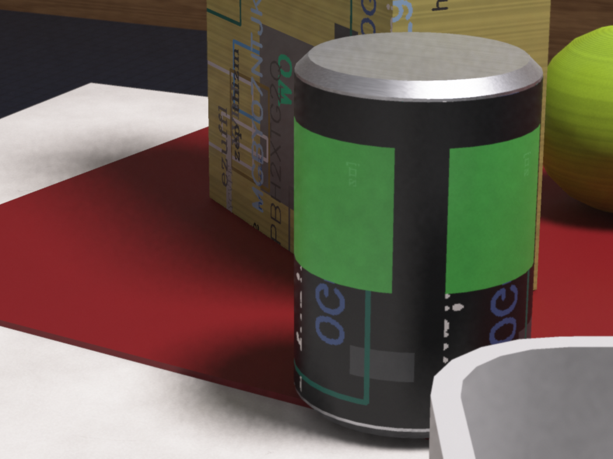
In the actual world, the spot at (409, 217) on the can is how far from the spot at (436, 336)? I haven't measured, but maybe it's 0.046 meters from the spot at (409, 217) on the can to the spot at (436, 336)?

Approx. 0.038 meters

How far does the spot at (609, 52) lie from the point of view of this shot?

Approx. 0.699 meters

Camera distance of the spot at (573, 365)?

Approx. 0.457 meters

